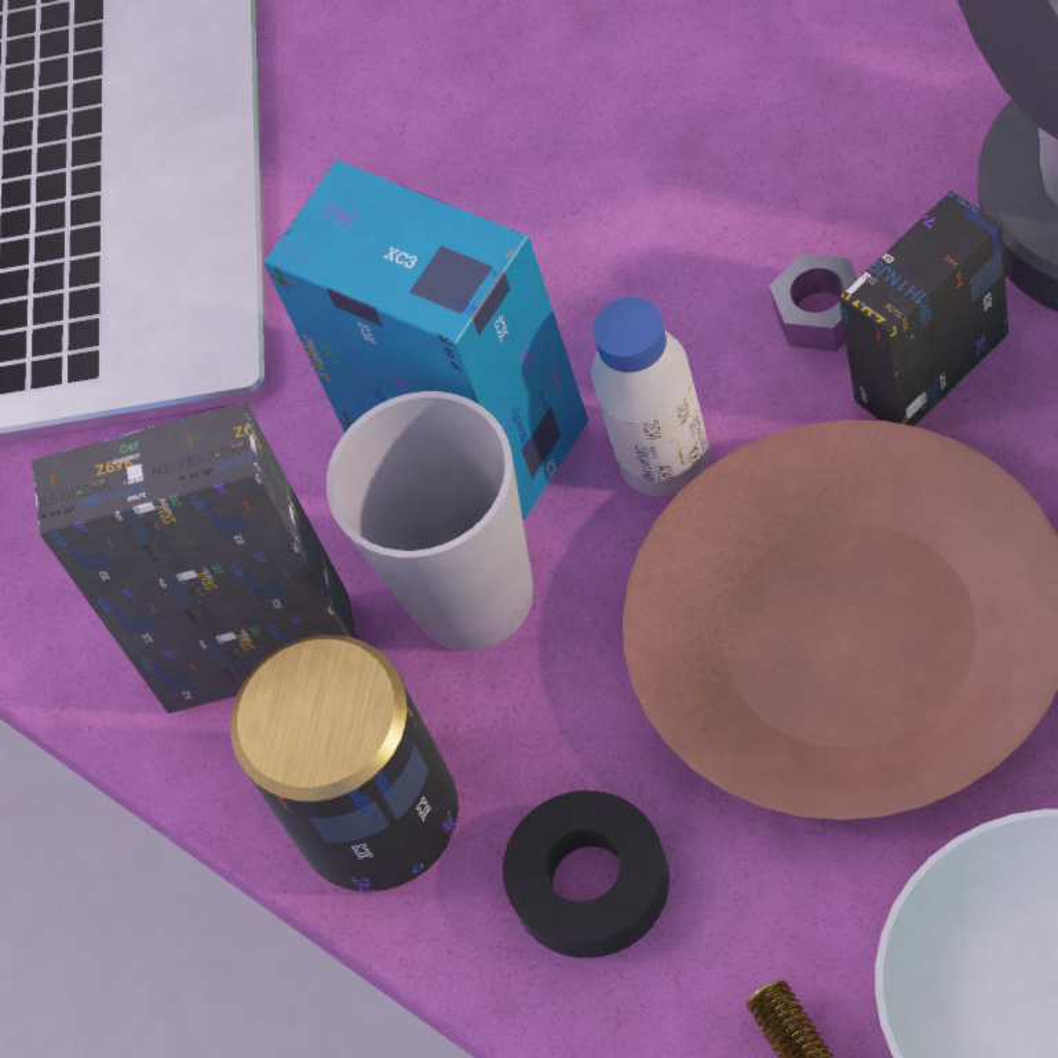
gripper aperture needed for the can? around 7.1 cm
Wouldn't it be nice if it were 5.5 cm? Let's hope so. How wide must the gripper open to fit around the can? around 7.1 cm
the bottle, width around 4 cm
